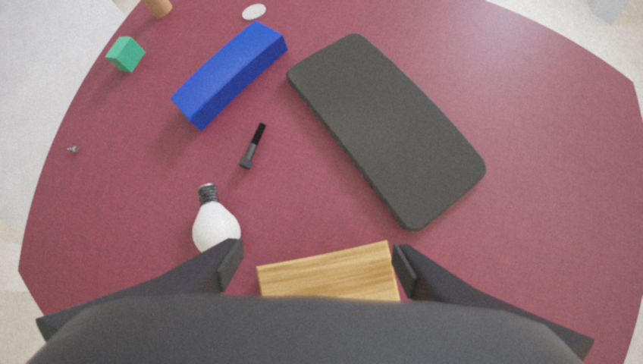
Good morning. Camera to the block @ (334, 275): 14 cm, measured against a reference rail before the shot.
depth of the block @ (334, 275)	14 cm
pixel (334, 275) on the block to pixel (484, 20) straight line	26 cm
